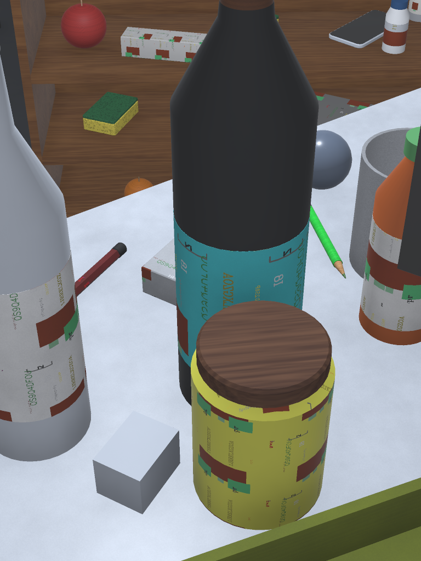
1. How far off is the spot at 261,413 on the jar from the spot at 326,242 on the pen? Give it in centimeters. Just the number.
32.3
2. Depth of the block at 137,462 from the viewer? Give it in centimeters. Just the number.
57.7
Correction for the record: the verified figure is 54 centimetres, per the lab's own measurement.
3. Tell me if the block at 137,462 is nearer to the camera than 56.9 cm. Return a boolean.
True
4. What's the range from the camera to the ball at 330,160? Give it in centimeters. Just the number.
78.8
